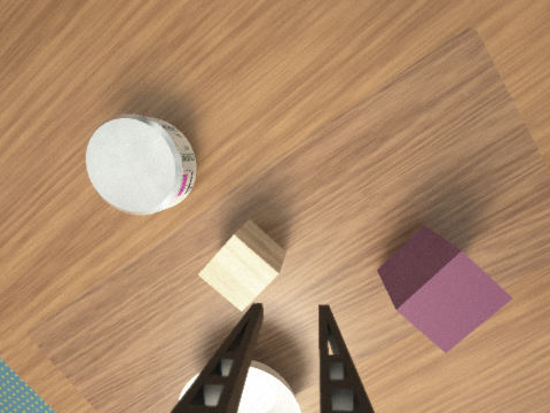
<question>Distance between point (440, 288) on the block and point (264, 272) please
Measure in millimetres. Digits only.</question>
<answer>134</answer>
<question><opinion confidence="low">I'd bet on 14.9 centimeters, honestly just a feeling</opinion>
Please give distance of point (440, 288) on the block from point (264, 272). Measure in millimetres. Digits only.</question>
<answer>134</answer>
